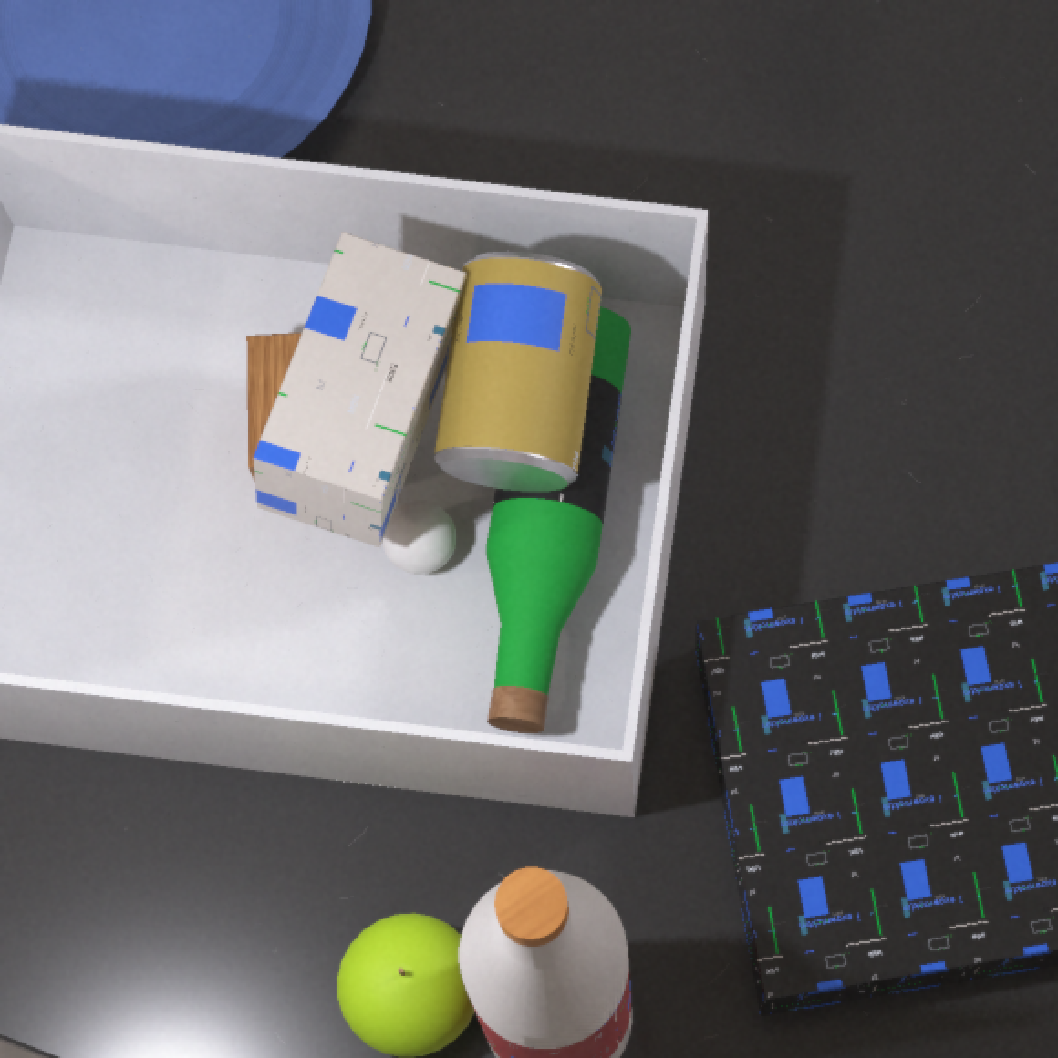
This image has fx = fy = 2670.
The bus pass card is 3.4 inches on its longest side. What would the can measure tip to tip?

4.8 inches

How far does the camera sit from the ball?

55.9 inches

